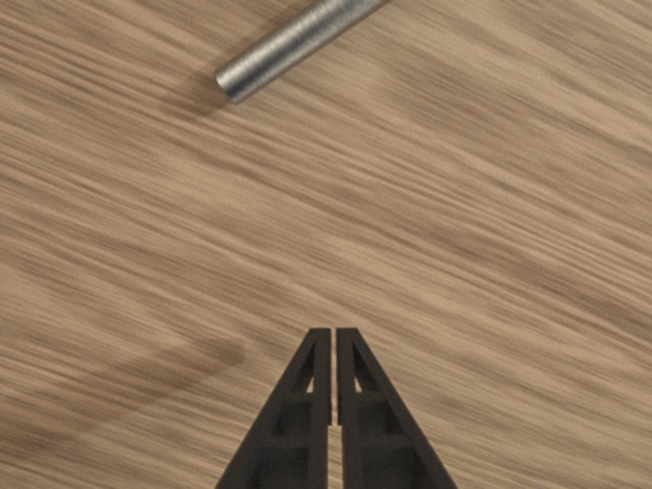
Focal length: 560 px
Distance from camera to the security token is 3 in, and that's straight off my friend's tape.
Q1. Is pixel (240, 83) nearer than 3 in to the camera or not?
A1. No

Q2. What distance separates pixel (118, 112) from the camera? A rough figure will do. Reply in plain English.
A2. Pixel (118, 112) has a depth from the camera of 4 in.

